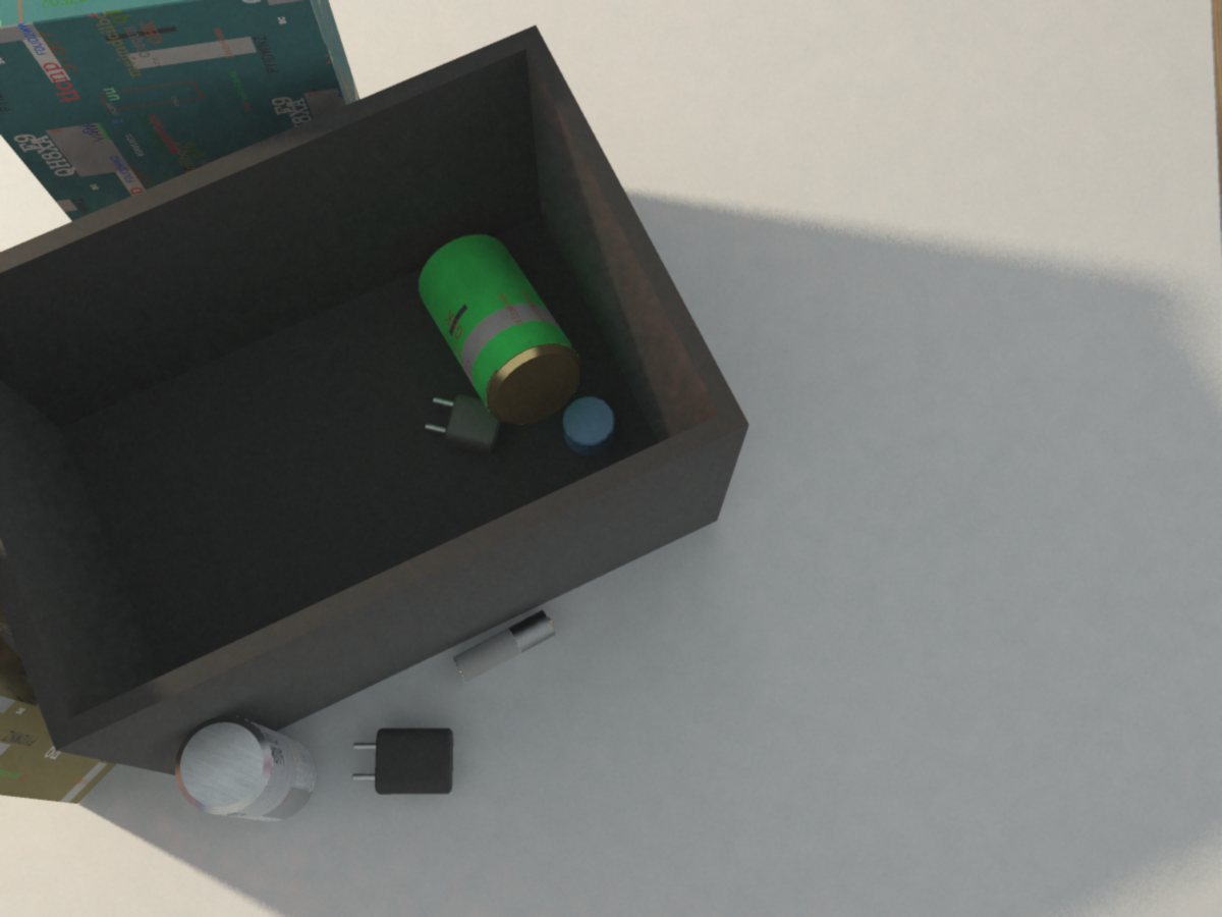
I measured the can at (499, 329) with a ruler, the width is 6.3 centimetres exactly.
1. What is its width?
6.3 centimetres
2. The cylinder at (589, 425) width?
approximately 3.2 centimetres
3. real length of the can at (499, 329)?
approximately 13 centimetres
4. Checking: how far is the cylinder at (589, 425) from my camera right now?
approximately 93.7 centimetres
